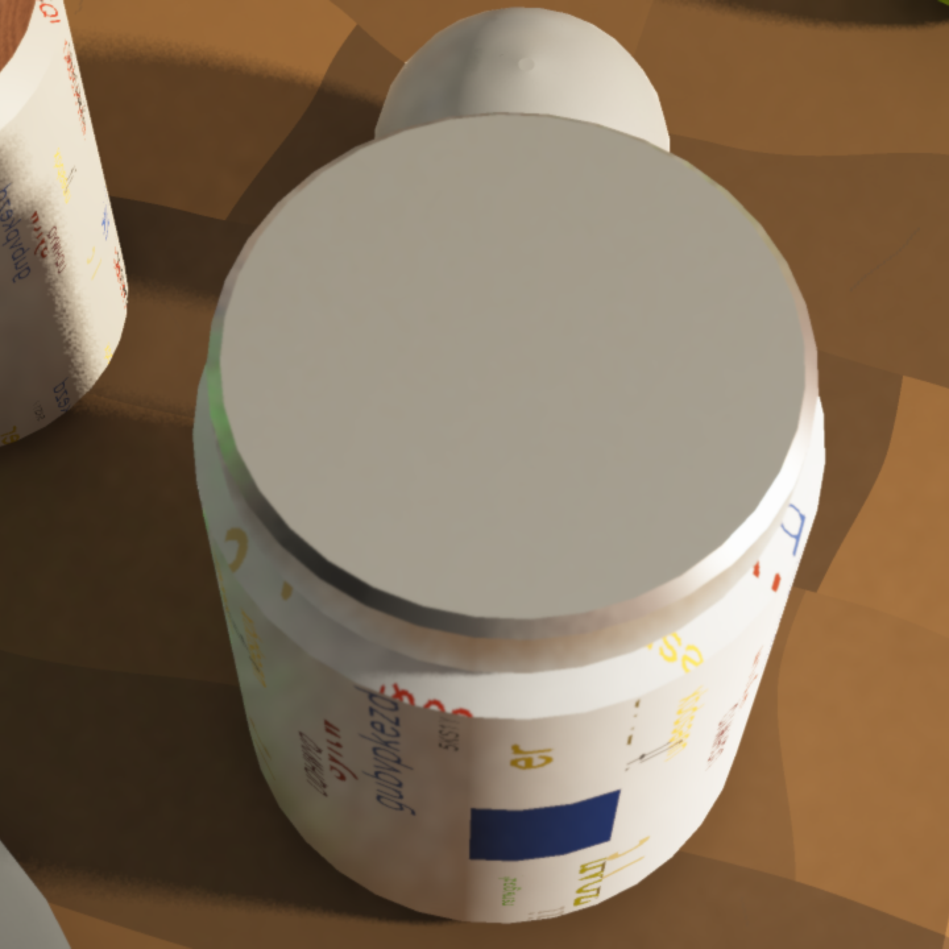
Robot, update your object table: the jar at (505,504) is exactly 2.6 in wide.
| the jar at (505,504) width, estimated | 2.6 in. |
